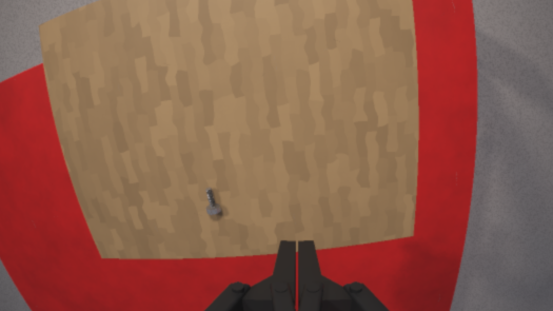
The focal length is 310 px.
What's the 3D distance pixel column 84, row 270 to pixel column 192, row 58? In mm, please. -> 322
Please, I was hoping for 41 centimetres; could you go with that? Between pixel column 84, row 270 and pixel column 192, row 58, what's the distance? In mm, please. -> 322
